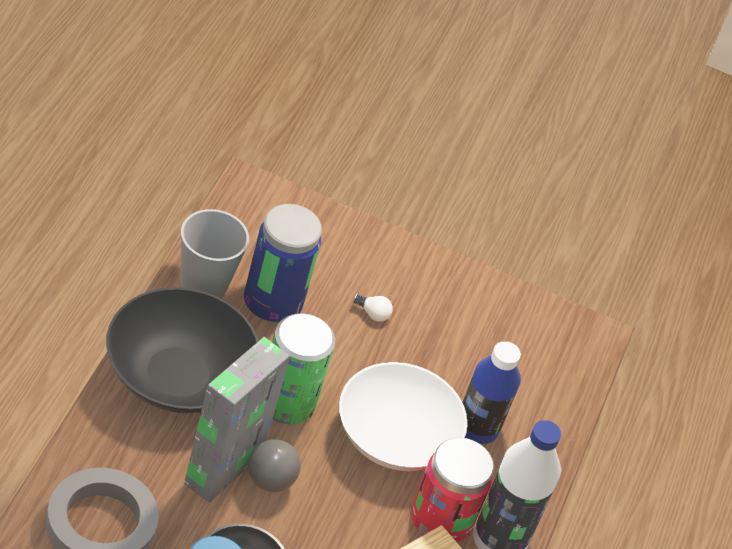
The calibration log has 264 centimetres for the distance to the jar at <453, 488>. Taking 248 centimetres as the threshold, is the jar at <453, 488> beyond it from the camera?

yes

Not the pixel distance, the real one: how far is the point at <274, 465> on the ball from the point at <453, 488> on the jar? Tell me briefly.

I get 23 centimetres.

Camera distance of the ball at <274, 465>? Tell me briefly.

268 centimetres.

